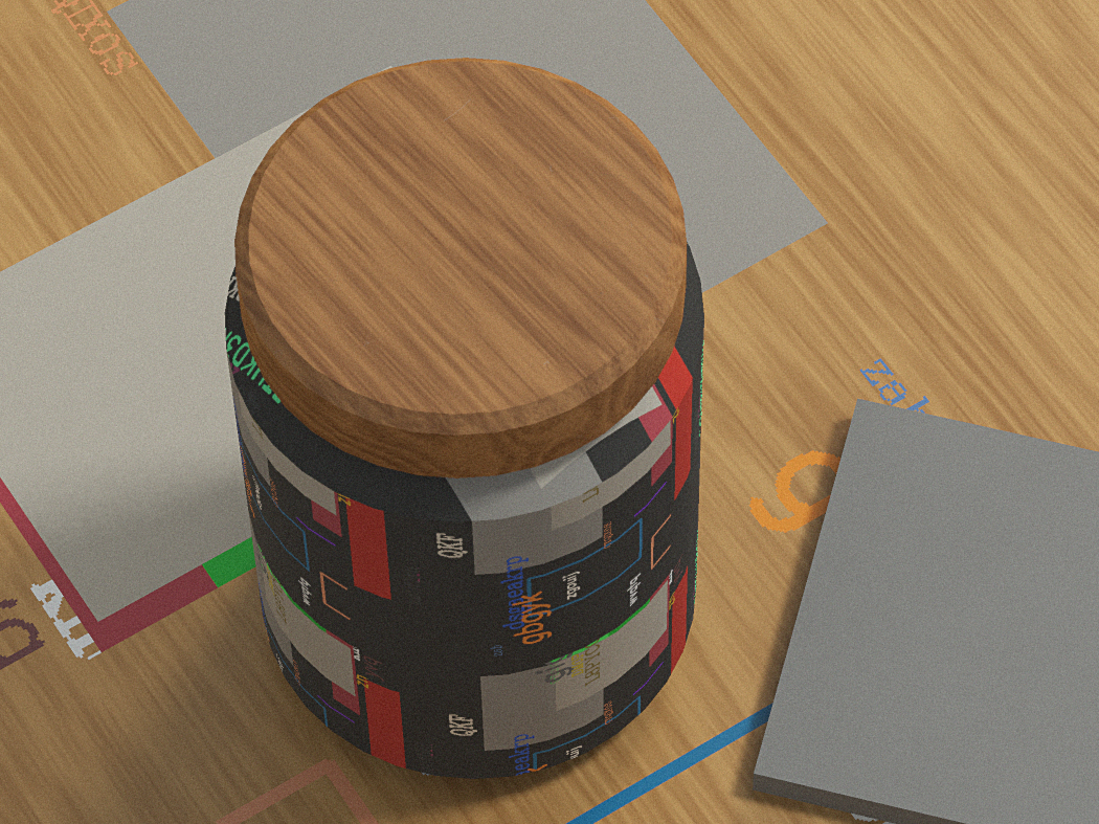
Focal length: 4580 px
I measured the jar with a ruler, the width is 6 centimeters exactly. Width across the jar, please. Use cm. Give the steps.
Physical size = 6.0 cm (given)
There's nothing to calculate: the width is 6.0 cm.
